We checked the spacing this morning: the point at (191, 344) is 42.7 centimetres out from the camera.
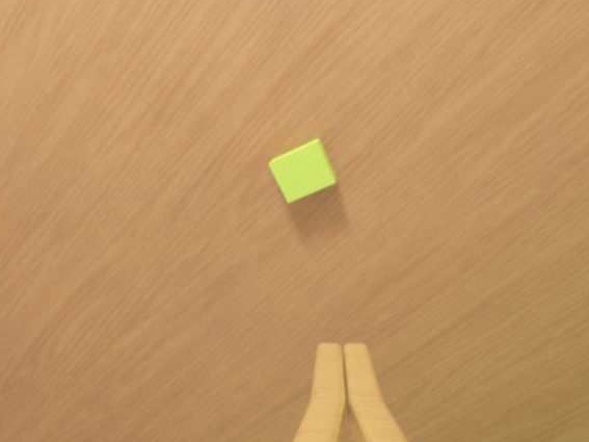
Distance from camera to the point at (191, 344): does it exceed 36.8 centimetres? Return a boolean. true
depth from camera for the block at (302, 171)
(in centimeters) 32
